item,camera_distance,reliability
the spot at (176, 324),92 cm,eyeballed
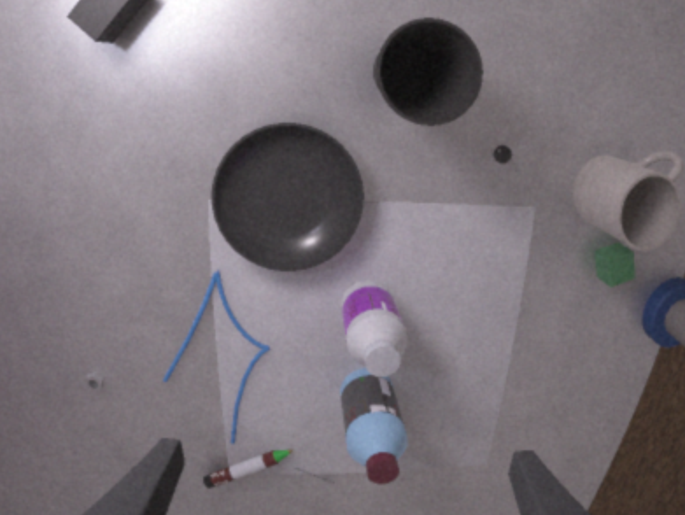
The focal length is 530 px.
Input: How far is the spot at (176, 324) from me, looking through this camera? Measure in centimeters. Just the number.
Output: 54.3
